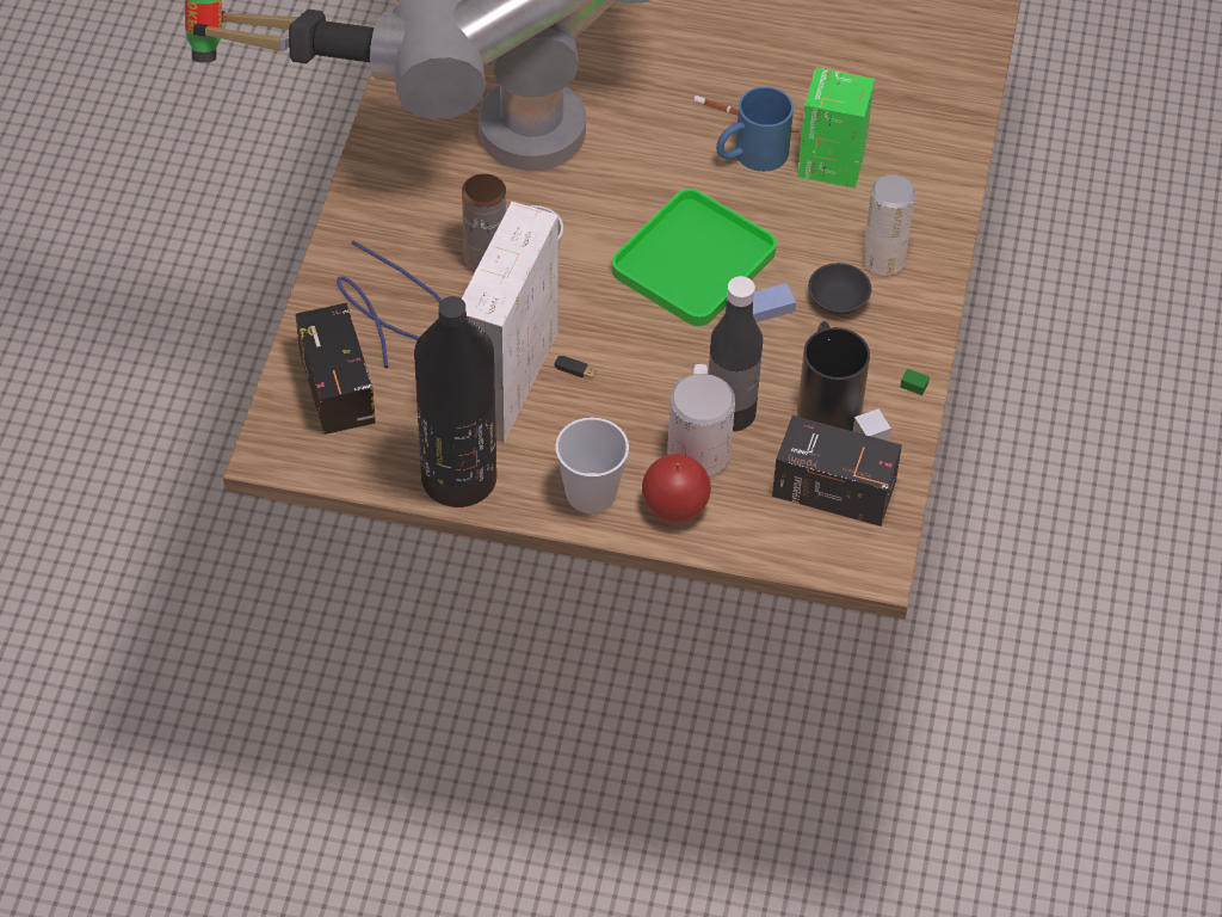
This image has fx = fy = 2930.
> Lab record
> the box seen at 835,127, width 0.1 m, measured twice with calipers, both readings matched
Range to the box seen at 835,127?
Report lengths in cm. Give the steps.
Actual size = 10.0 cm (from the question)
Edges: (804, 121), (867, 133)
Size in the image = sqrt((867 - 804)^2 + (133 - 121)^2) = 64 px
Depth = focal length * actual size / size in the image = 2930 * 10.0 / 64 = 457.8 cm
